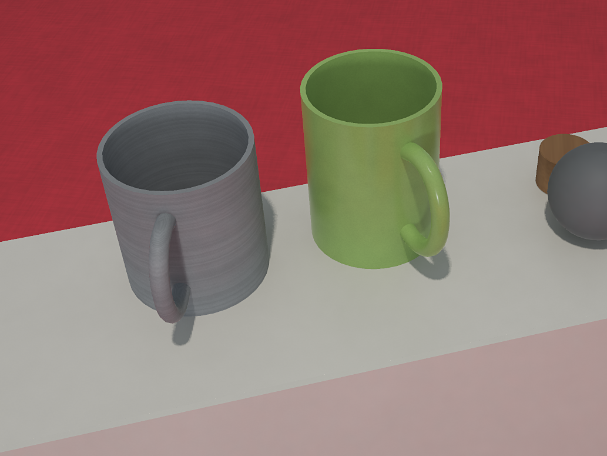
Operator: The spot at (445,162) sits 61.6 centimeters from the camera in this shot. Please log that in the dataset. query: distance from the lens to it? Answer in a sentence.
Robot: The answer is 61.6 centimeters.
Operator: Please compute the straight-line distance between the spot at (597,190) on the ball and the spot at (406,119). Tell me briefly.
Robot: 11.9 centimeters
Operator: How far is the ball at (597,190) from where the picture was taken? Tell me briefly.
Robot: Depth: 51.3 centimeters.
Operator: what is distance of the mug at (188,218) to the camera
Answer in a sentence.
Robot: It's 48 centimeters away.
